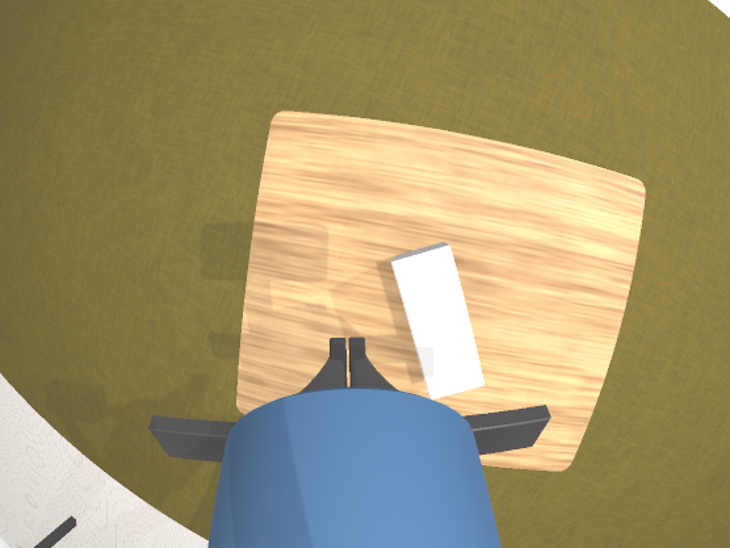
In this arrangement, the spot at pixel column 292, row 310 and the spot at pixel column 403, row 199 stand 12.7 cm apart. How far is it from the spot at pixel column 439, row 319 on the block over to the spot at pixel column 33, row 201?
48.1 cm
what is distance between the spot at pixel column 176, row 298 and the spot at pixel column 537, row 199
32.3 cm
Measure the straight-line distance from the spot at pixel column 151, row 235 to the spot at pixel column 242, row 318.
12 cm
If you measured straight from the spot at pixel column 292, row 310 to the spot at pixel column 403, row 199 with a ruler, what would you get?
12.7 cm
